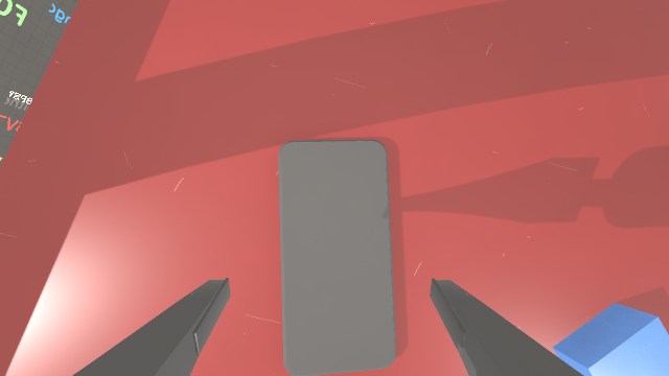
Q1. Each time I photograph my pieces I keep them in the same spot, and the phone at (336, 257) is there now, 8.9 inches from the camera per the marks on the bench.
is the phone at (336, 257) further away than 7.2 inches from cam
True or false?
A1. True

